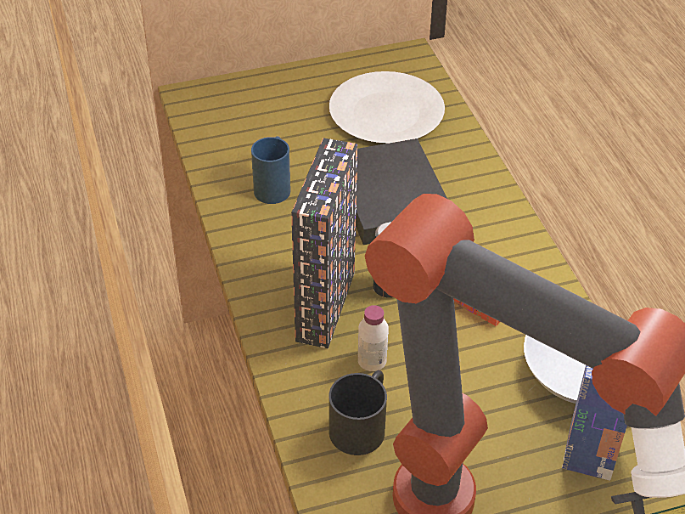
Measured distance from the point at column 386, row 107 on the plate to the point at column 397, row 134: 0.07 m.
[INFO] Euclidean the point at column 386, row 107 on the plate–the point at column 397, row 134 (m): 0.07
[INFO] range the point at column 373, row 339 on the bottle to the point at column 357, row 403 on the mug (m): 0.08
